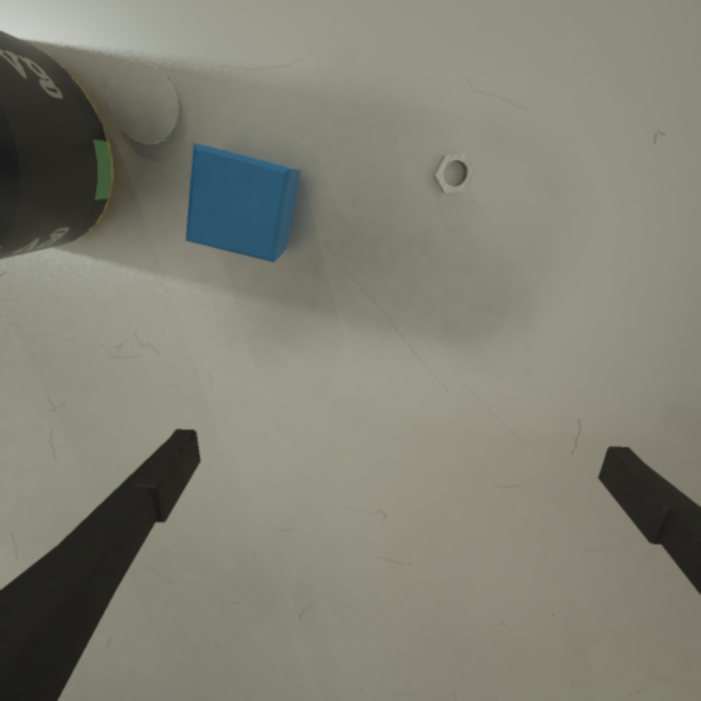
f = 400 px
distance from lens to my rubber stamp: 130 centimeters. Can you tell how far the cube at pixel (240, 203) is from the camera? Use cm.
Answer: About 9.8 centimeters from the camera.
